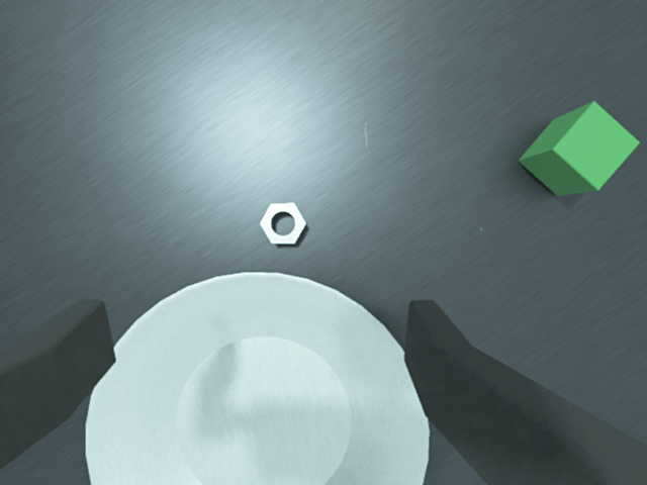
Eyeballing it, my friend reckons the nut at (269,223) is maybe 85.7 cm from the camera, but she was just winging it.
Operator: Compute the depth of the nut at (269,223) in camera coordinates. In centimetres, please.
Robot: about 17.7 cm
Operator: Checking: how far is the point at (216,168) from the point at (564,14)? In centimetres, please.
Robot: about 19.6 cm
